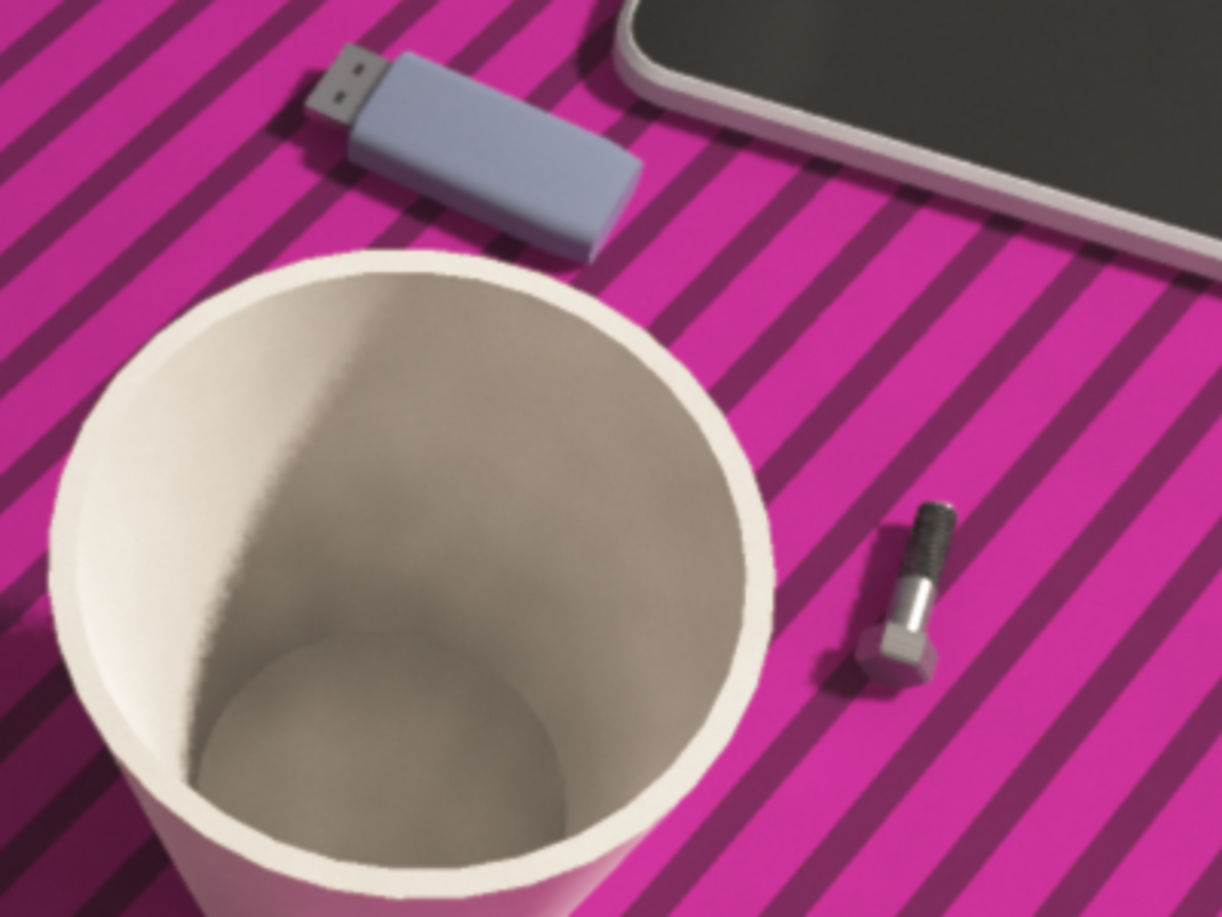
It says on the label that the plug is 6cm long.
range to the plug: 47cm
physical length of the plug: 6cm
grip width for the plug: 2cm
